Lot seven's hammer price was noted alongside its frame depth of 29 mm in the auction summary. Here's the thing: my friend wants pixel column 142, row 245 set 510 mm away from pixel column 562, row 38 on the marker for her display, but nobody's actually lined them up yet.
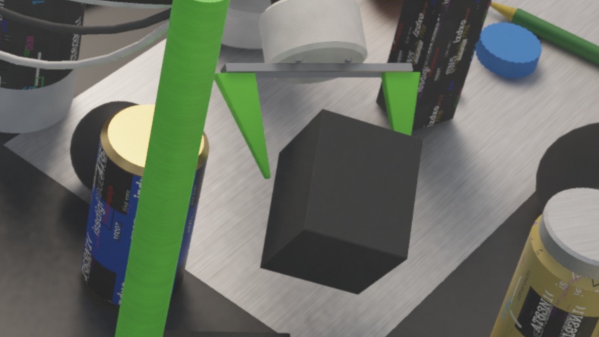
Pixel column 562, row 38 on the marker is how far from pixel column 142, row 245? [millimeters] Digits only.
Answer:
622
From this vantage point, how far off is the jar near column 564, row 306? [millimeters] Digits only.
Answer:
1021
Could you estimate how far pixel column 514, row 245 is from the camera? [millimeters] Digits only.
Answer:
1222
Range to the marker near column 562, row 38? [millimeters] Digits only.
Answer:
1395
